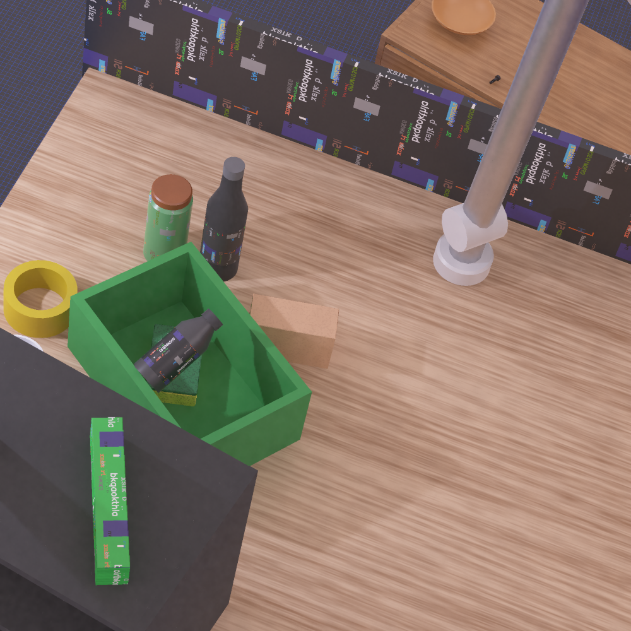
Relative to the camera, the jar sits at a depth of 2.61 meters.
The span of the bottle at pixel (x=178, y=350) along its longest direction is 0.13 meters.
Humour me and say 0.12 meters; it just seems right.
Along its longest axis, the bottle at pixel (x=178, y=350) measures 0.13 meters.
